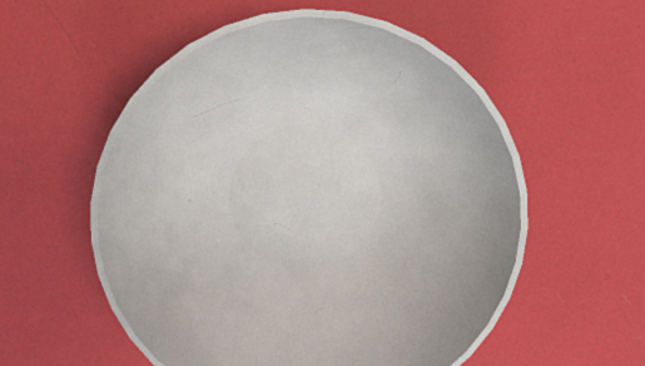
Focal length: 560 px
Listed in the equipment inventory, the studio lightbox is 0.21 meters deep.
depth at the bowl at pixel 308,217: 0.3 meters.
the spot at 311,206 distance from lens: 0.3 meters.
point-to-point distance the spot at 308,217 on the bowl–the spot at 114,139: 0.11 meters.
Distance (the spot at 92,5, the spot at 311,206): 0.15 meters.
